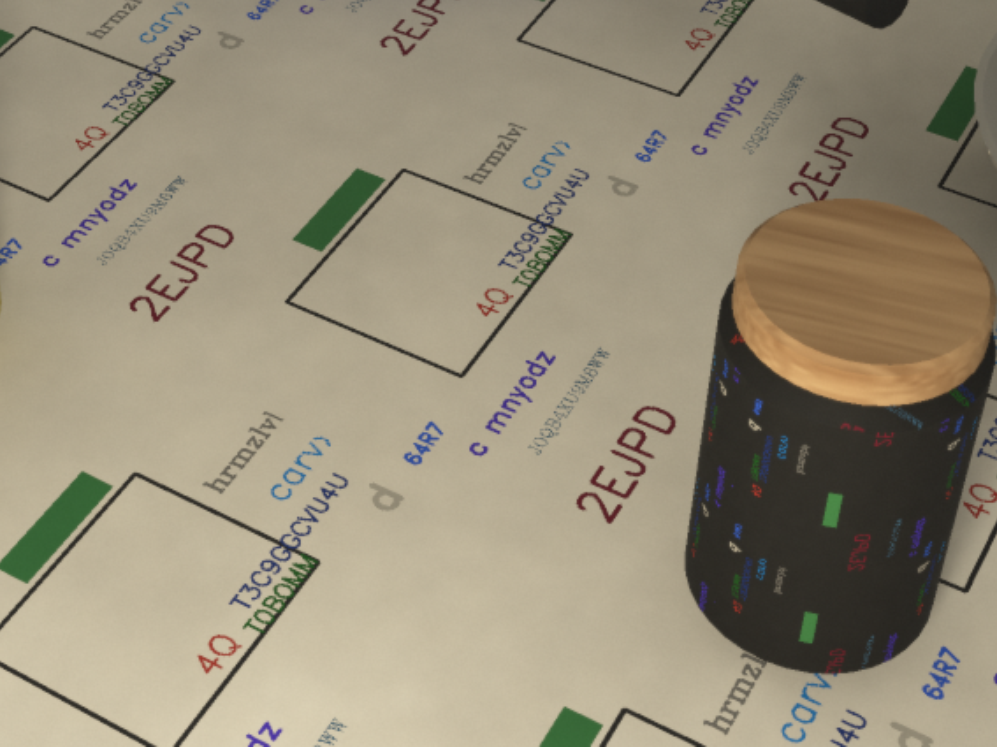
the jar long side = 140 millimeters
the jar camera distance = 577 millimeters
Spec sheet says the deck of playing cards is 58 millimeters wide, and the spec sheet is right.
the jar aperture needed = 71 millimeters
